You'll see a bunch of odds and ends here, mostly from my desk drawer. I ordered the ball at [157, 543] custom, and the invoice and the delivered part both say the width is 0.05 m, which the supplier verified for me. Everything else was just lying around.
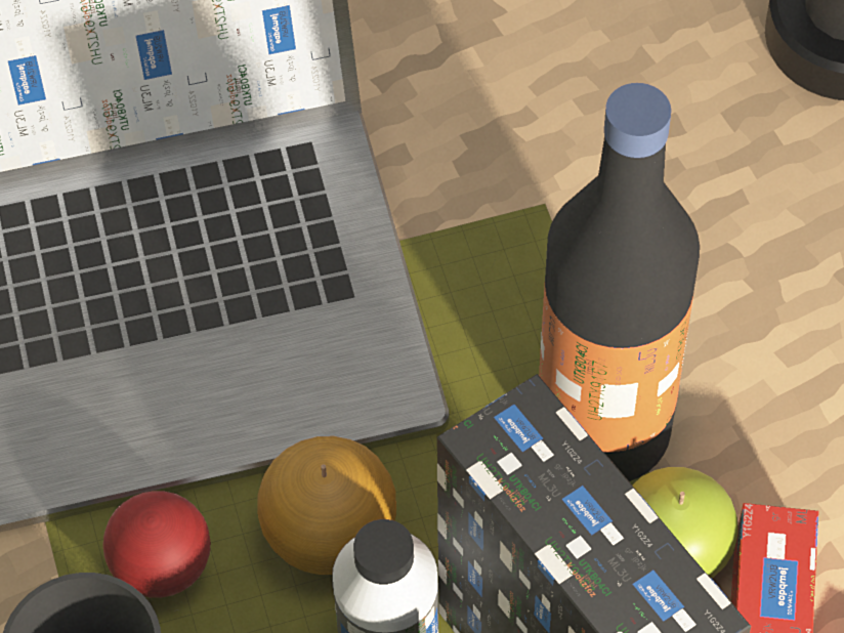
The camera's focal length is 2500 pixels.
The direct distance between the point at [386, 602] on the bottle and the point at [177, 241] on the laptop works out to 0.27 m.
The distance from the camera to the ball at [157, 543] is 1.19 m.
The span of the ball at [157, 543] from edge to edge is 0.05 m.
